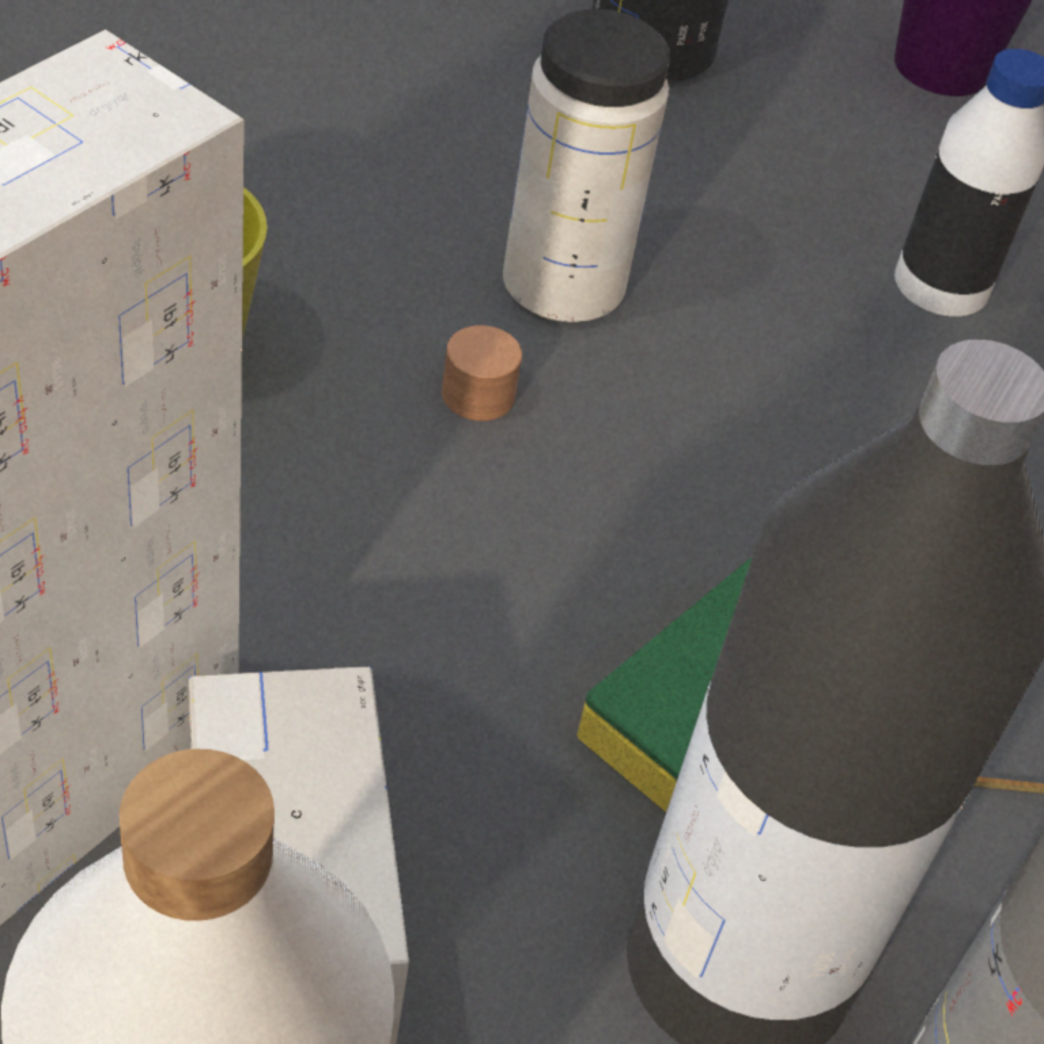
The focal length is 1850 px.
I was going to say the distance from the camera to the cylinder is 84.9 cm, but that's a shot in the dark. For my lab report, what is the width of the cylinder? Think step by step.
Distance ≈ 86.0 cm
Edges: (445, 368), (516, 378)
Size in pixels = √((516 - 445)² + (378 - 368)²) = 72 px
Actual size = distance · size in pixels / focal length = 86.0 · 72 / 1850 = 3.3 cm
